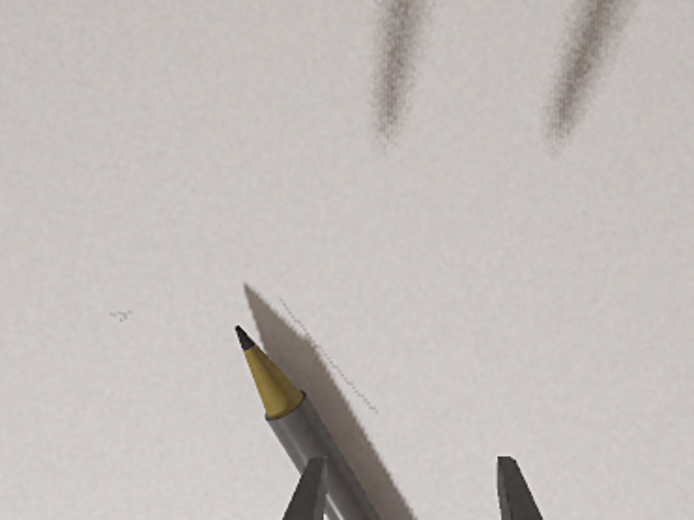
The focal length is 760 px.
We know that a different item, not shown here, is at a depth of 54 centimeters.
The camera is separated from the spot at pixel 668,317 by 12.4 centimeters.
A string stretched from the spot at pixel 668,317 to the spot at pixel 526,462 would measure 3.6 centimeters.
